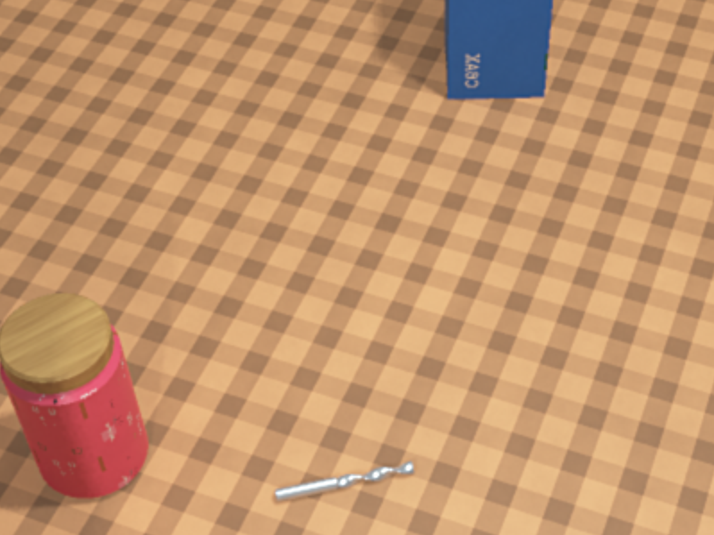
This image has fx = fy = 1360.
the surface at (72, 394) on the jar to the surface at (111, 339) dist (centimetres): 4
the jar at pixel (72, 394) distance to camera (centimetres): 76
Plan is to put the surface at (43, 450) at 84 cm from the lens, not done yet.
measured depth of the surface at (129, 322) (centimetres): 93
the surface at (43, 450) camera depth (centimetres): 80
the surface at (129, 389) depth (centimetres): 80
